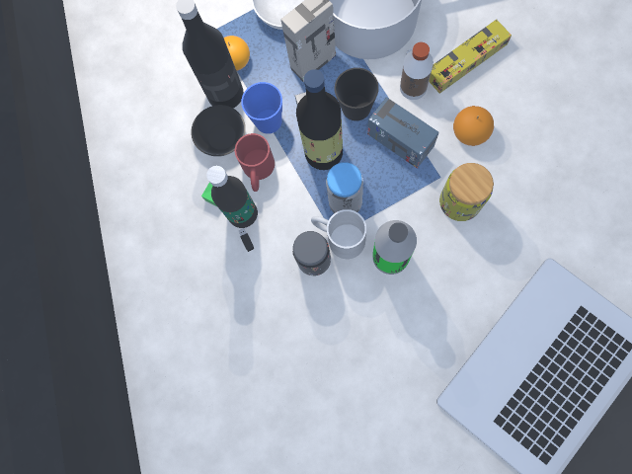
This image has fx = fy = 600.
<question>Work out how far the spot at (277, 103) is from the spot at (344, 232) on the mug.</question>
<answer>11.2 inches.</answer>
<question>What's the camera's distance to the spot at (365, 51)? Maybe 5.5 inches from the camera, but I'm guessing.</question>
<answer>47.1 inches.</answer>
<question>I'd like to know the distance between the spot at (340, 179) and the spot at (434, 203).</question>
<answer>9 inches.</answer>
